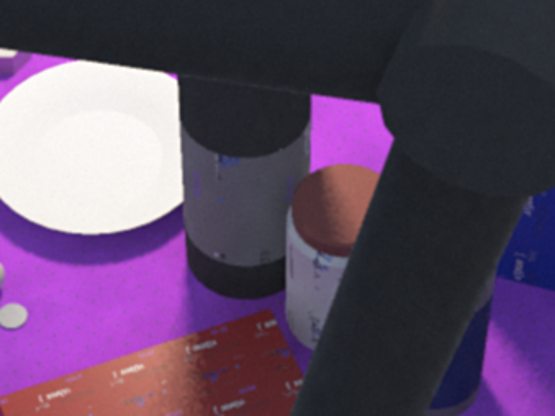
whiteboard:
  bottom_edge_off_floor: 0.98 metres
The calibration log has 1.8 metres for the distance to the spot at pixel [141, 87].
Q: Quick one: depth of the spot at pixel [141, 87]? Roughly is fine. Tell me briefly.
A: 1.8 metres.
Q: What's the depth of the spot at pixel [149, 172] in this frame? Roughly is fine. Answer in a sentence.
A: The camera is 1.8 metres from the spot at pixel [149, 172].
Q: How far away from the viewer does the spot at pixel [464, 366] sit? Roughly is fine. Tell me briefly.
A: Depth: 1.6 metres.
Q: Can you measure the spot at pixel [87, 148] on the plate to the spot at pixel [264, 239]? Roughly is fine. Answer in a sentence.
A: I get 0.2 metres.
